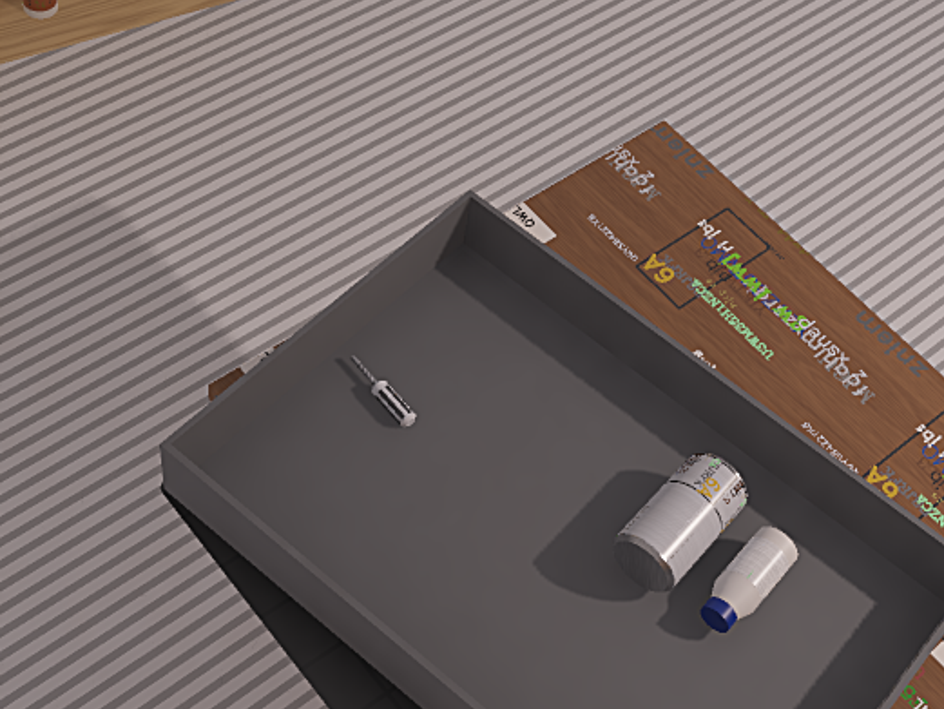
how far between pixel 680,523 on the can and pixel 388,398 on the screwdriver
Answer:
~0.29m
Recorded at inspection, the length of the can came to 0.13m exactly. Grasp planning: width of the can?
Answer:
~0.06m
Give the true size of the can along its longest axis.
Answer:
0.13m
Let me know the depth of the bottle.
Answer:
~1.35m
